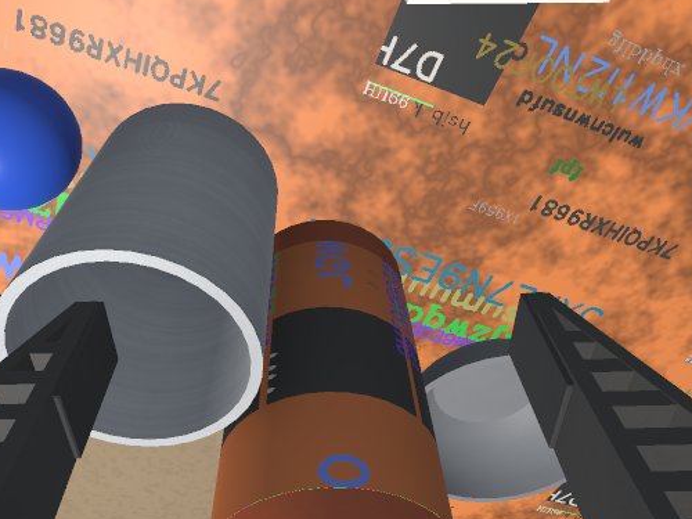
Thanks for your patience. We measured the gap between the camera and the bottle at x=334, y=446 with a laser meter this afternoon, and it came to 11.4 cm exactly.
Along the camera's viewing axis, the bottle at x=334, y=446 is 11.4 cm out.
